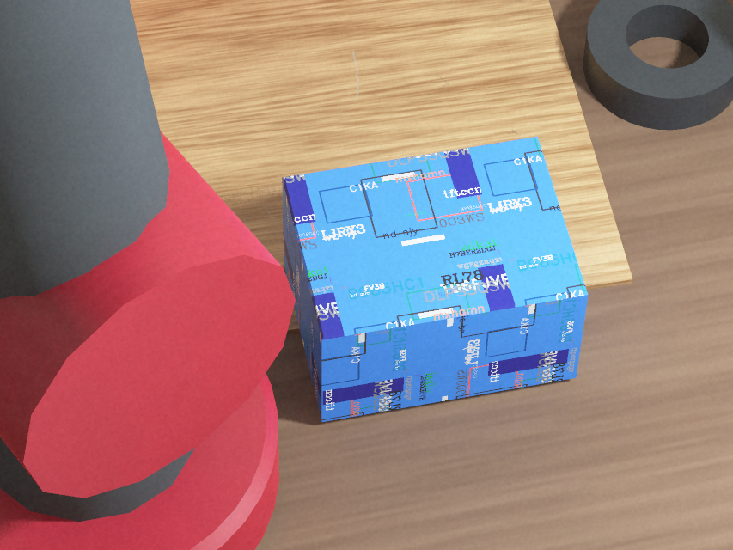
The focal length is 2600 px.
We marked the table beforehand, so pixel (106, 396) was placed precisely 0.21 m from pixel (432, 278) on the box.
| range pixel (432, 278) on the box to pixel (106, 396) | 0.21 m |
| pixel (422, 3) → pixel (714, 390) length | 0.263 m |
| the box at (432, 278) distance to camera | 1.129 m |
